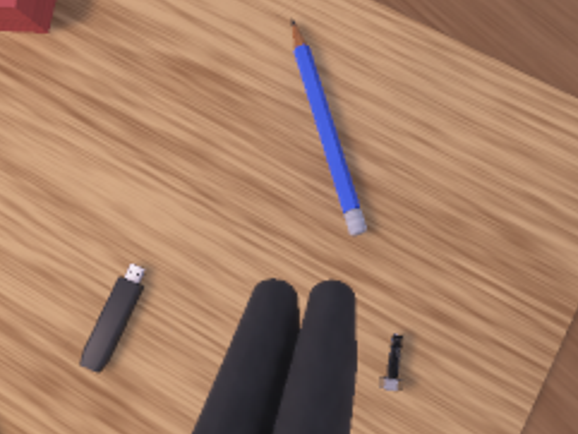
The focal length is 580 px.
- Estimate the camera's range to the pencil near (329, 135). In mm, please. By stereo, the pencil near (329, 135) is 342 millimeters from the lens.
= 342
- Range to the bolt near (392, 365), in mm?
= 318
